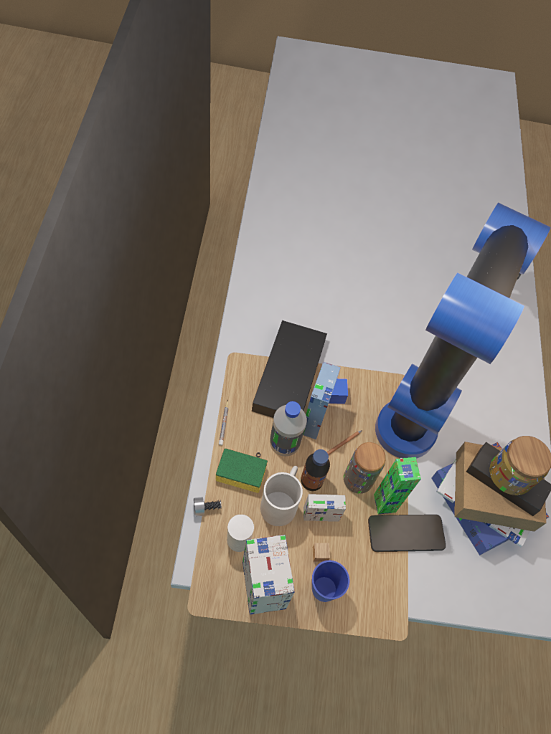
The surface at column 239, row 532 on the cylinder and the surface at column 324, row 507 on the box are 7 inches apart.
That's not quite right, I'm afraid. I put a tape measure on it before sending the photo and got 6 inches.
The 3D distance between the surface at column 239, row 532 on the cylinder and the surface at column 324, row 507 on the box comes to 6 inches.
